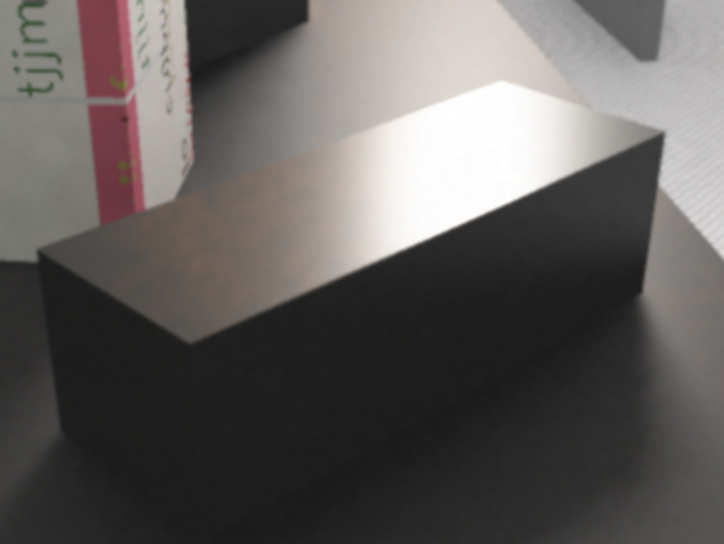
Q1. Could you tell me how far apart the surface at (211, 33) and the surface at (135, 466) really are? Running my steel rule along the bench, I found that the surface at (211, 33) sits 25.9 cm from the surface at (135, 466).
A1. 25.9 cm.

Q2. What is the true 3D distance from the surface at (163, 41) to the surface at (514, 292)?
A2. Approximately 12.4 cm.

